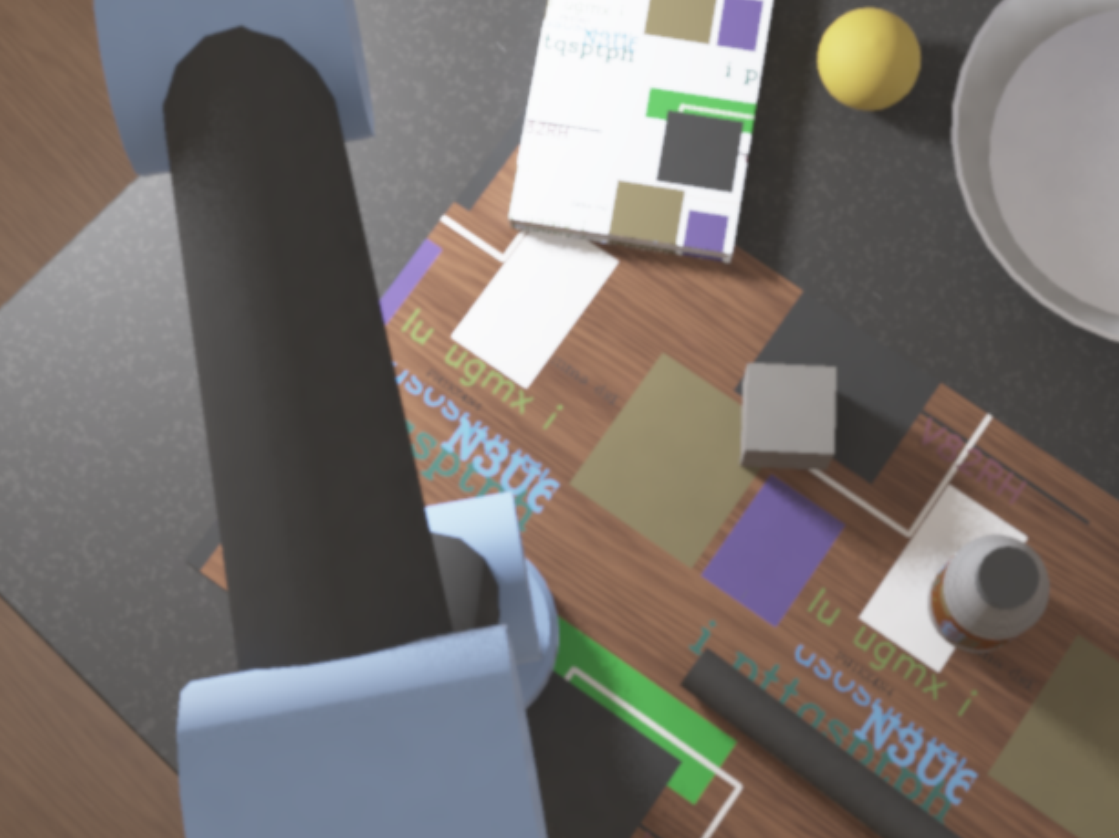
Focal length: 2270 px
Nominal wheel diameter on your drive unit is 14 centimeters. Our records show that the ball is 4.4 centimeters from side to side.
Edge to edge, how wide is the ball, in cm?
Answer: 4.4 cm
